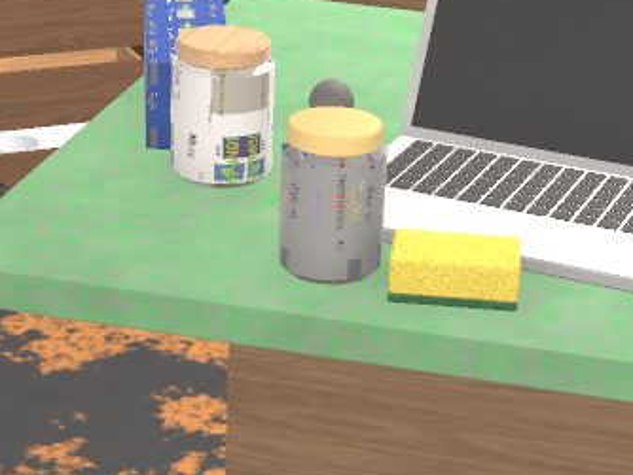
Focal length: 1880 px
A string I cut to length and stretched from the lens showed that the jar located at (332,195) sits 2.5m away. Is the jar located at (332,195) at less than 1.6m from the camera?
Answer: No.
